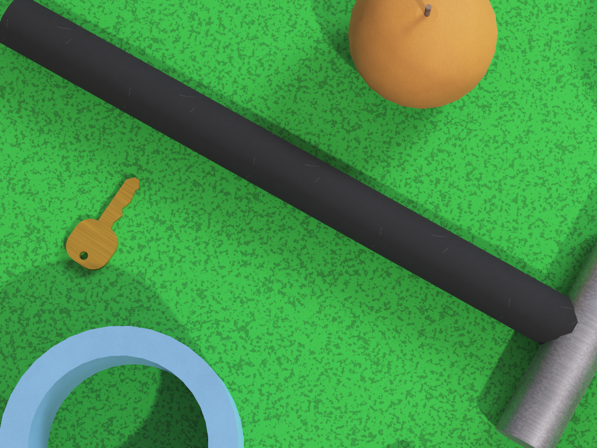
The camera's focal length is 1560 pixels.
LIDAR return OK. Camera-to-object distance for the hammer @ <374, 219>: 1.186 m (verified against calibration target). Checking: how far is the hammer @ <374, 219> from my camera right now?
1.186 m.

